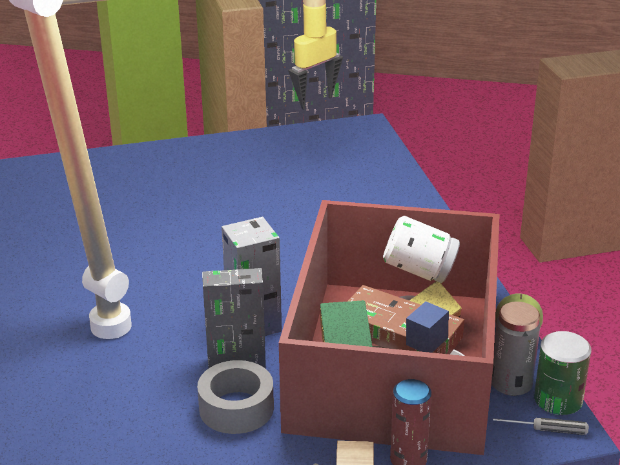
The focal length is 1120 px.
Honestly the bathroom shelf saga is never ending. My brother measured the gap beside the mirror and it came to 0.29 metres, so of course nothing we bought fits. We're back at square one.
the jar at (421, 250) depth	1.8 metres
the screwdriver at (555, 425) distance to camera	1.7 metres
